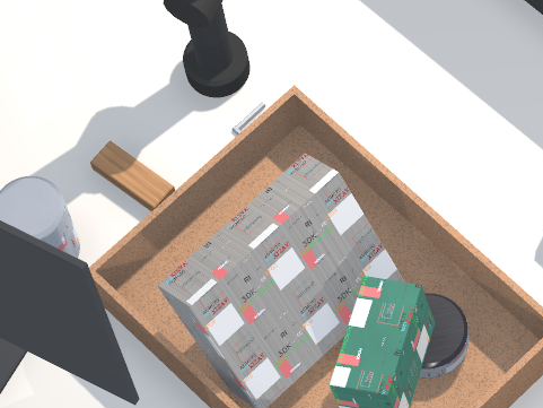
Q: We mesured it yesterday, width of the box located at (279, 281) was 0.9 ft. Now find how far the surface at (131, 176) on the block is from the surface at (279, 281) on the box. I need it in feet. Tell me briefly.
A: 1.1 ft
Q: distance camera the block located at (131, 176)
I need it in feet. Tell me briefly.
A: 12.8 ft.
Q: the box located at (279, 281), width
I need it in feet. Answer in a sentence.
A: No need to estimate: it's 0.9 ft.
